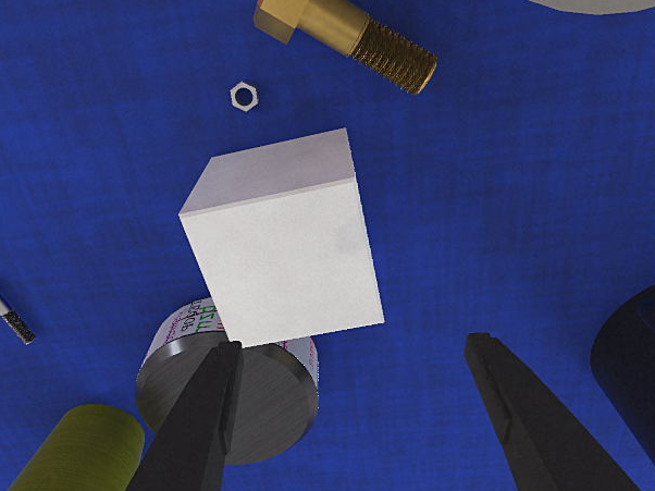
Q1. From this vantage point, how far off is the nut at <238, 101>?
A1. around 185mm

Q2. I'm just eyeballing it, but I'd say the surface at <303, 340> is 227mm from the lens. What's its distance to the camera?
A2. around 228mm

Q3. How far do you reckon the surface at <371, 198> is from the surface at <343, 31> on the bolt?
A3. around 73mm

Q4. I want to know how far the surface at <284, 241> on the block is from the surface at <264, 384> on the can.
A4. around 88mm

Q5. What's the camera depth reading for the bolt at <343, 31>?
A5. around 158mm

